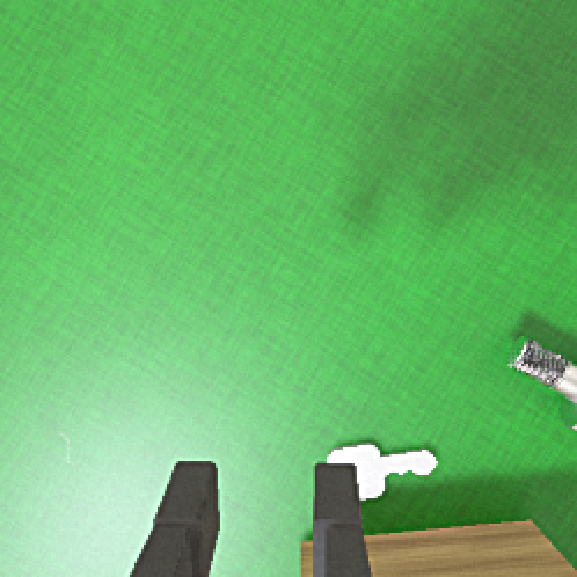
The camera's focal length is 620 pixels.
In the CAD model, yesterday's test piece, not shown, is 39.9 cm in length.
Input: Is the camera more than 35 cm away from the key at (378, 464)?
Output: no
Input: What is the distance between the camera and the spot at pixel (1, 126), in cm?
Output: 22.5 cm
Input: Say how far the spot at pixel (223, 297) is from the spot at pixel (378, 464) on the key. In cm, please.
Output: 8.3 cm
